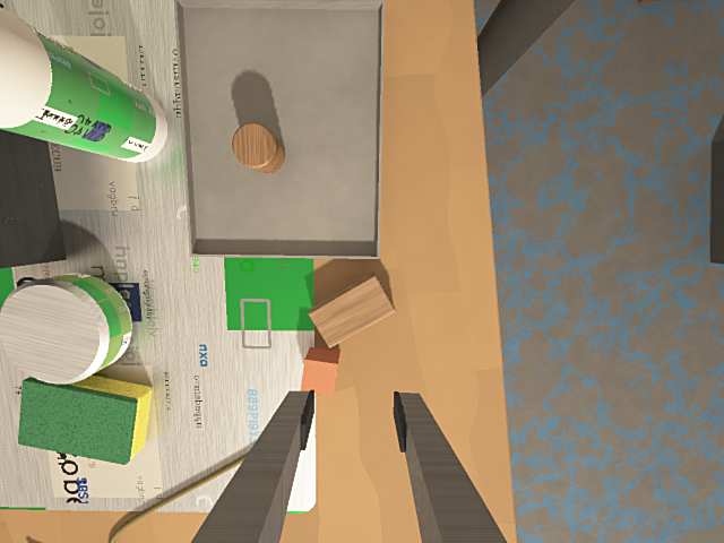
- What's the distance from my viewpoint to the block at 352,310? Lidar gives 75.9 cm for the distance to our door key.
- approximately 27.1 cm
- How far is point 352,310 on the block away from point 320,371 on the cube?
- approximately 5.5 cm
